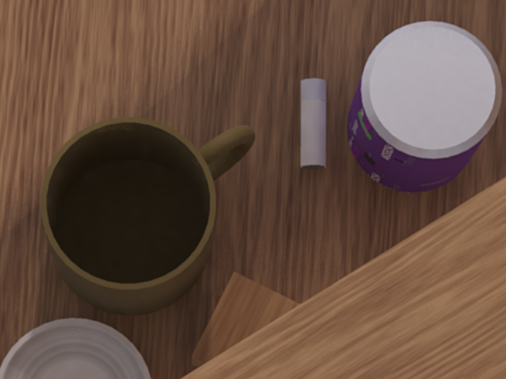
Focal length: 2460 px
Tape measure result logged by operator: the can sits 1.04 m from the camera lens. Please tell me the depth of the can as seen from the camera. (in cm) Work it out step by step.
Depth = 104.0 cm (given)
So the depth is 104.0 cm.
